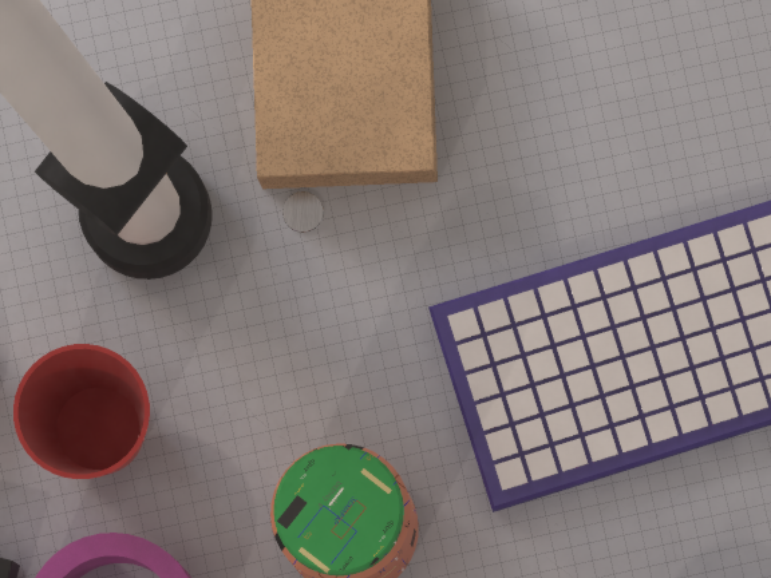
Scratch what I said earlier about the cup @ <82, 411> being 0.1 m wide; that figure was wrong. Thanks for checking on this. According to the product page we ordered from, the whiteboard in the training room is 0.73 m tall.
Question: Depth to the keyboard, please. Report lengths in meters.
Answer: 2.86

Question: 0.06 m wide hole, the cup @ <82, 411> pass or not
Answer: no

